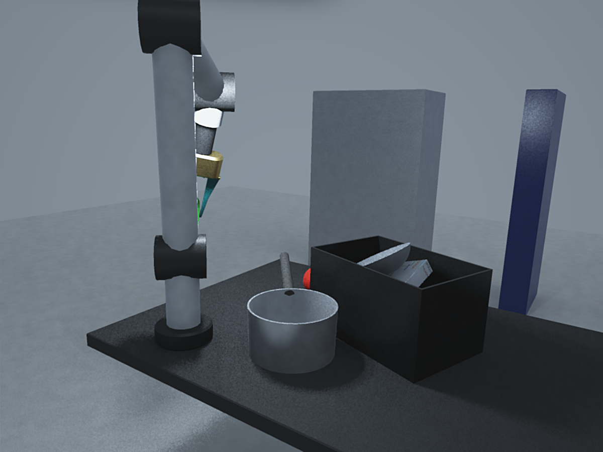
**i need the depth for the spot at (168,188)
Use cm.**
Roughly 81.4 centimeters

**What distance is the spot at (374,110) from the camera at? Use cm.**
Roughly 291.8 centimeters

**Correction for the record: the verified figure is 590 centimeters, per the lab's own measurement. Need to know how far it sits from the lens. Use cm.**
590 centimeters

